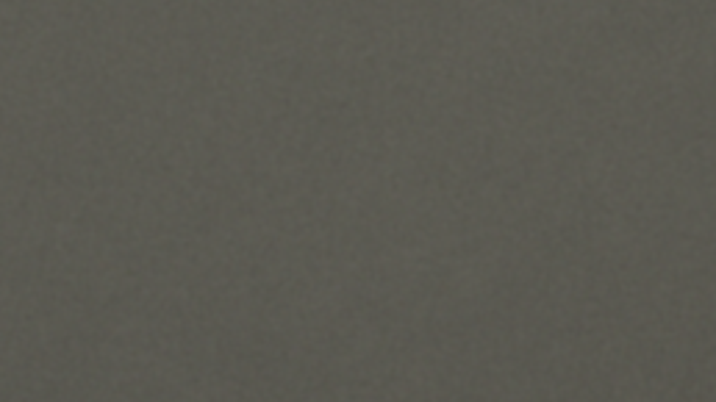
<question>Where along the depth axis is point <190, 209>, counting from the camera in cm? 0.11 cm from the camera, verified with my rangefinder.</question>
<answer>0.11 cm can't be right. It looks like about 7.3 cm.</answer>
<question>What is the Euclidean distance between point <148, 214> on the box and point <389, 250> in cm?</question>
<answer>Estimated: 1.6 cm.</answer>
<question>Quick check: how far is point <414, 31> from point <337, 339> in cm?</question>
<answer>That's roughly 2.2 cm.</answer>
